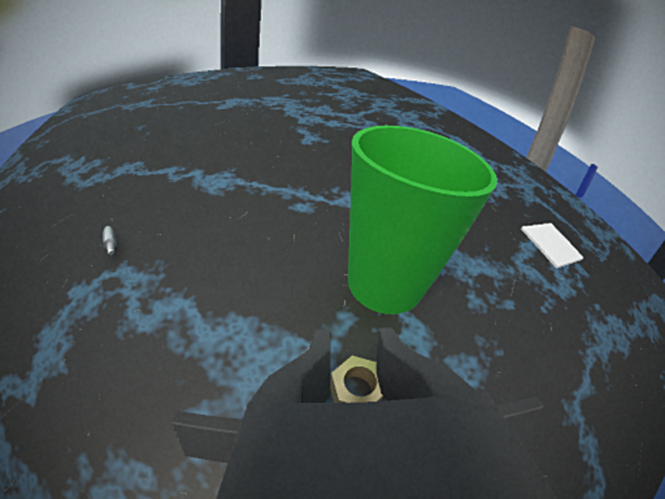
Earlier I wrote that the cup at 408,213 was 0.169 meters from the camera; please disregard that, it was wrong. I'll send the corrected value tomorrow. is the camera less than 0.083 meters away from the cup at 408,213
no
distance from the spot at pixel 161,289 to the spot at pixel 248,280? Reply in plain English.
The distance is about 0.061 meters.
